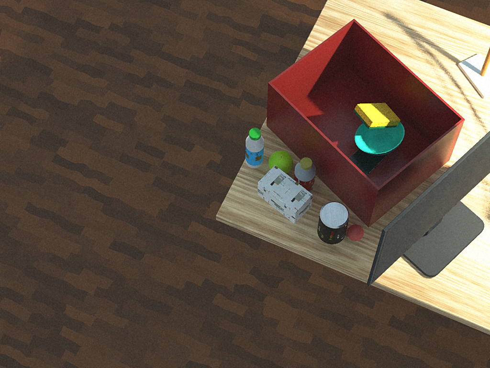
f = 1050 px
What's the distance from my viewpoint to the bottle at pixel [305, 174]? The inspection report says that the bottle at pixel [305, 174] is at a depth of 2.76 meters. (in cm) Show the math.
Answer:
Depth = 276.0 cm (your figure)
So the depth is 276.0 cm.
